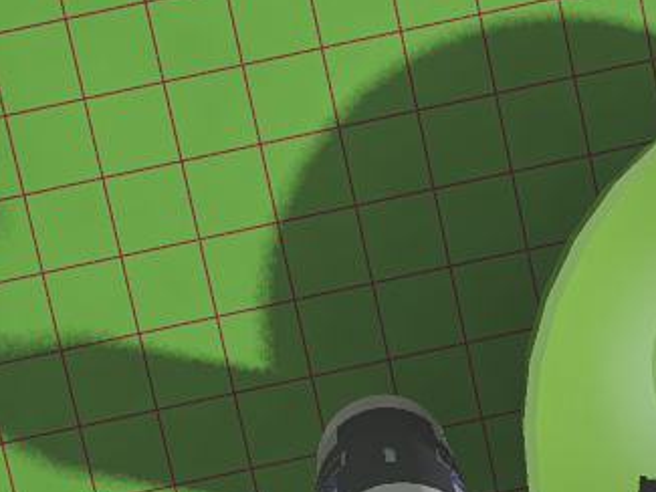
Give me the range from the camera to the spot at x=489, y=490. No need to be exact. 0.3 m
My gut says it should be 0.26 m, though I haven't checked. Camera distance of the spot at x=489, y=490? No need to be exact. 0.3 m
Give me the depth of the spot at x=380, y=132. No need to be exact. 0.29 m
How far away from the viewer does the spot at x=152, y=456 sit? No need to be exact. 0.3 m
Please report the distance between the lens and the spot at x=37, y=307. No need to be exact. 0.29 m
